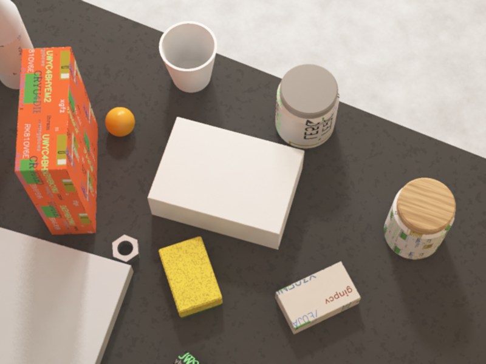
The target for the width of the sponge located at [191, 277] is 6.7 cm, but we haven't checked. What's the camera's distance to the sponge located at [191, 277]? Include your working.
Physical size ~ 5.6 cm
Edge pixels: (169, 284), (212, 270)
Apparent size = sqrt((212 - 169)**2 + (284 - 270)**2) = 45 px
Focal length ~ 910 px
Distance = focal length * physical size / apparent size = 910 * 5.6 / 45 = 113.2 cm
